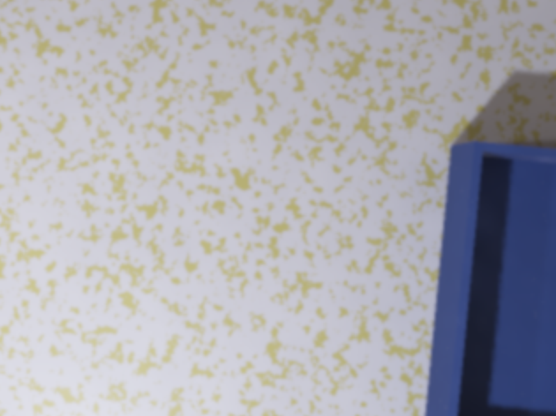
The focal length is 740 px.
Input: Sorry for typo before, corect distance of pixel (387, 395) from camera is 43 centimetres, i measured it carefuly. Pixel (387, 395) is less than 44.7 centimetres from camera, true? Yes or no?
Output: yes
